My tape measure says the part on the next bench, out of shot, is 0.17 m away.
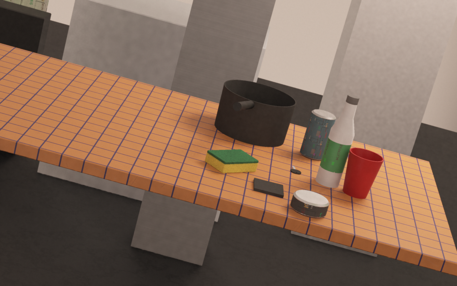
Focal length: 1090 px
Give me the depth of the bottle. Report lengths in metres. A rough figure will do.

2.7 m

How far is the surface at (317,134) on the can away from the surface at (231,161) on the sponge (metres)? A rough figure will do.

0.3 m

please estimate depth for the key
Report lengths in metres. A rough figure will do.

2.7 m

